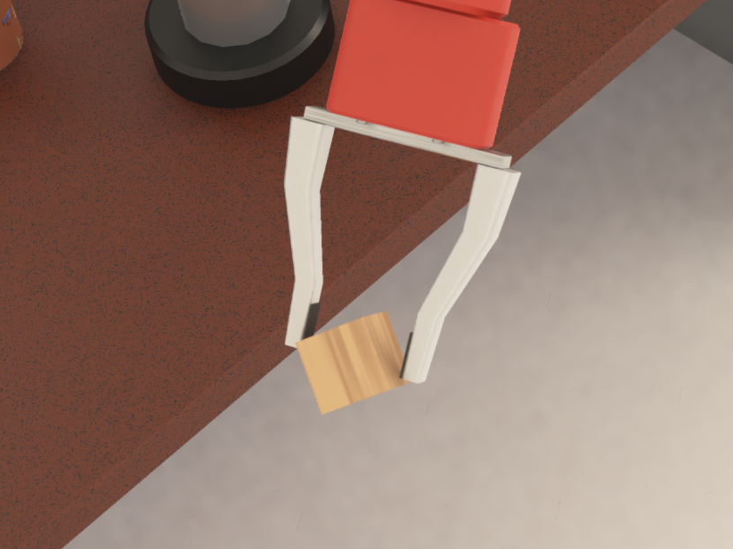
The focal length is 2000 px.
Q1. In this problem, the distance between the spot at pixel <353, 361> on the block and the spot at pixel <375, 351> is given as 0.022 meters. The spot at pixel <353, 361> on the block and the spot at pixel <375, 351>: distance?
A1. 0.022 meters

